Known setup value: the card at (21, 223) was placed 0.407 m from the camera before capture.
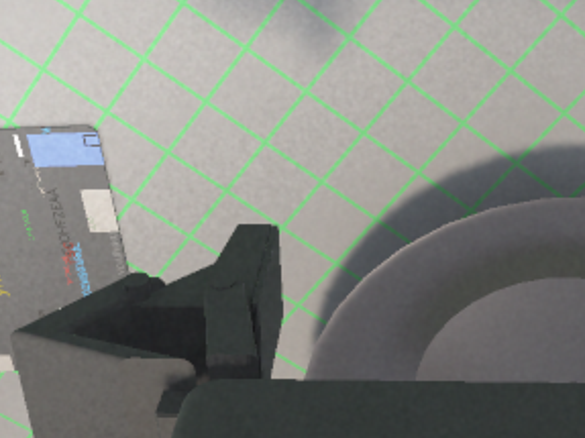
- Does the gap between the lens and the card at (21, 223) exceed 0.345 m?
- yes
